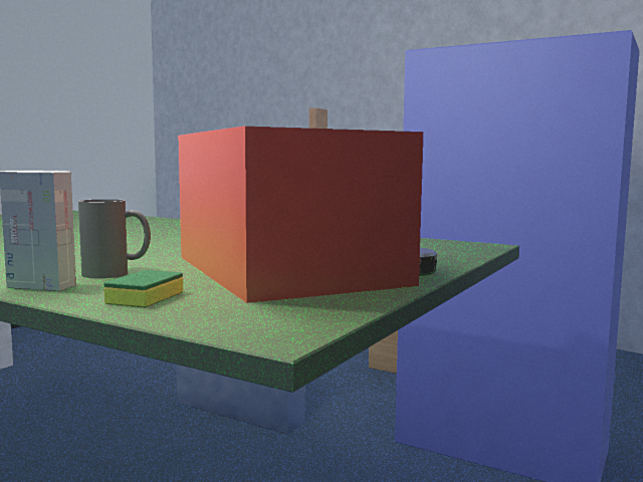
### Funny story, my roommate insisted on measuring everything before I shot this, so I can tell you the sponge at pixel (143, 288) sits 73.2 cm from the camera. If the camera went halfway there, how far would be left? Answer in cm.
36.6 cm

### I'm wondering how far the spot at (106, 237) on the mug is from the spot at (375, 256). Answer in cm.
40.5 cm

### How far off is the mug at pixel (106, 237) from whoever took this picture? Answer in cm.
90.6 cm

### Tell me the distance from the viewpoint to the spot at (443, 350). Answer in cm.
207.7 cm

